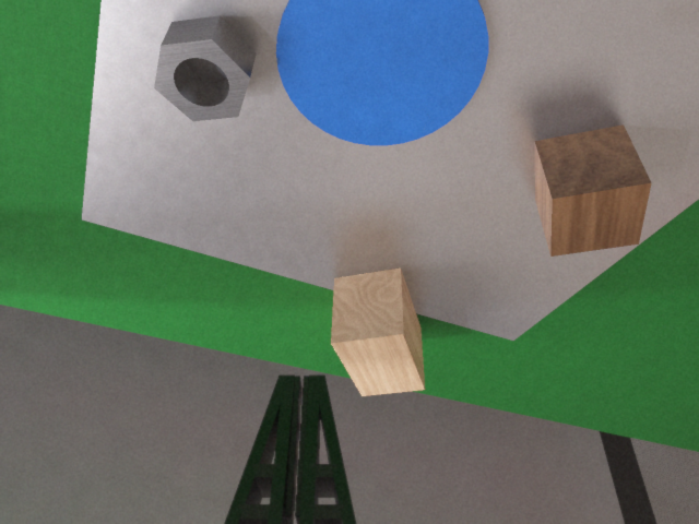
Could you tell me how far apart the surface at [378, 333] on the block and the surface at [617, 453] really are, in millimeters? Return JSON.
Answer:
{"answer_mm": 1458}
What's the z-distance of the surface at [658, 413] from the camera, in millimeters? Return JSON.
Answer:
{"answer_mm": 541}
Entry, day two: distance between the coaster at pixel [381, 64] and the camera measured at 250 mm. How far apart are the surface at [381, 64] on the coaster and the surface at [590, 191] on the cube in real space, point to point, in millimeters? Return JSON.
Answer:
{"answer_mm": 113}
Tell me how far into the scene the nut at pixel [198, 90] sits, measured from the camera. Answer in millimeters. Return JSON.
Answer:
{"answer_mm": 256}
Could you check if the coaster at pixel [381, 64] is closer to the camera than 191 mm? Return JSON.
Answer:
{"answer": false}
